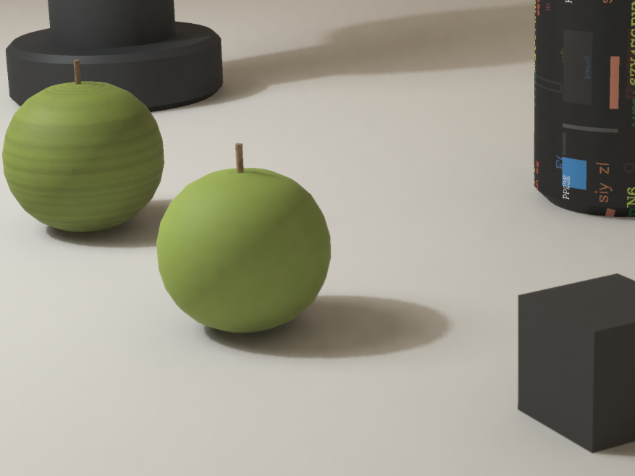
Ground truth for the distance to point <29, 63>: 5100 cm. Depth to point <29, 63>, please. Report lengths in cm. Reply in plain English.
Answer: Roughly 91.2 cm. The 5100 cm figure must have the wrong number or unit.
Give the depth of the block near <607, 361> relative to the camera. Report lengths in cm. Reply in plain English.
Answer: About 45.2 cm from the camera.
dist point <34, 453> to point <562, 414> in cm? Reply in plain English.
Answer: I'd say 15.6 cm.
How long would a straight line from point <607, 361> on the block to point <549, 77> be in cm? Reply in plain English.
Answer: Approximately 25.1 cm.
